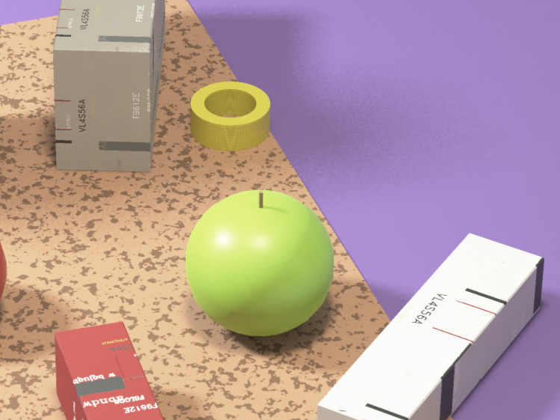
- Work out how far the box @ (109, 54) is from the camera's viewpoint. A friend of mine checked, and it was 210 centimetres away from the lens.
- 210 centimetres
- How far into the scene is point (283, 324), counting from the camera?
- About 197 centimetres
